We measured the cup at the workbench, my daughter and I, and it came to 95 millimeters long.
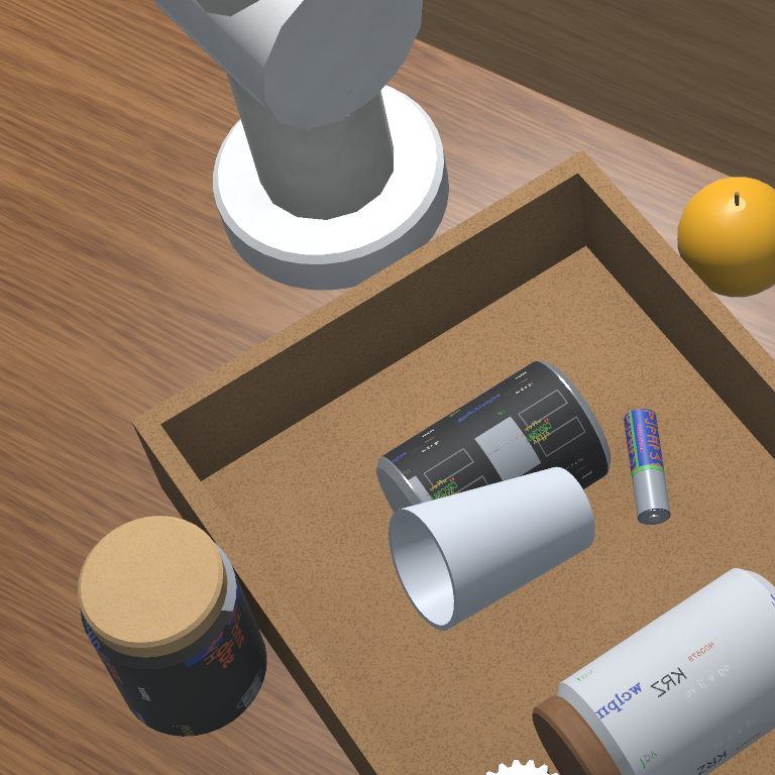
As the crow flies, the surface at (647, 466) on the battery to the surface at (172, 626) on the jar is 256 millimeters.
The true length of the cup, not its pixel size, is 95 millimeters.
